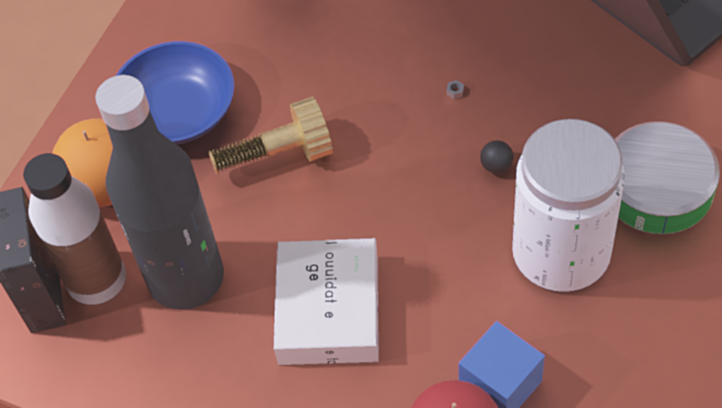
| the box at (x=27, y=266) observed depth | 946 millimetres |
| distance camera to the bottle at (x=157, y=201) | 903 millimetres |
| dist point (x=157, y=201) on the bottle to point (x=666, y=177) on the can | 380 millimetres |
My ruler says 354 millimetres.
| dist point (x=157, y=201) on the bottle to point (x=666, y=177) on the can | 354 millimetres |
